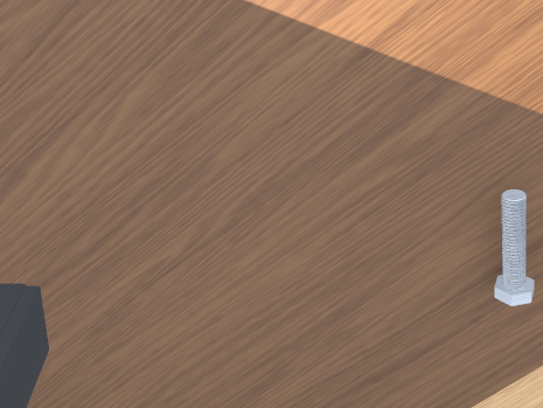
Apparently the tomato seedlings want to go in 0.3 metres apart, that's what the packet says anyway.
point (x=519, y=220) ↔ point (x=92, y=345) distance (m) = 0.32
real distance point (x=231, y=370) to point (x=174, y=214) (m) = 0.15
